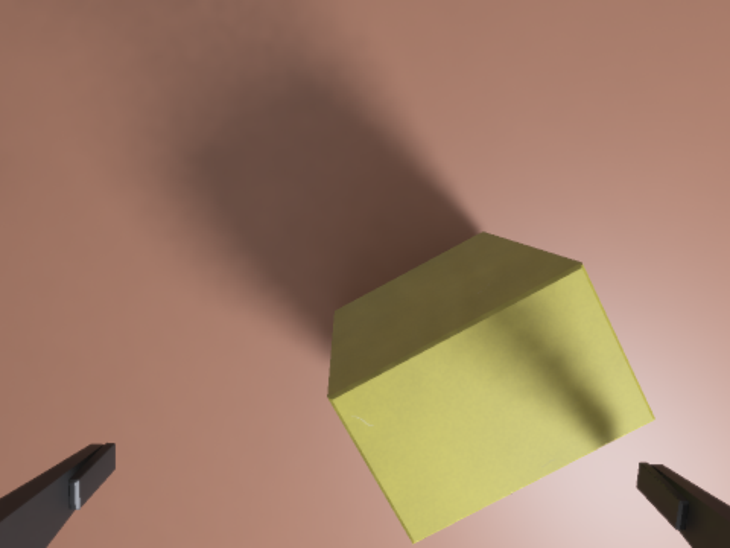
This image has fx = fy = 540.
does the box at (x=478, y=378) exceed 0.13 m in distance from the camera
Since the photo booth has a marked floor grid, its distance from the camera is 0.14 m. yes
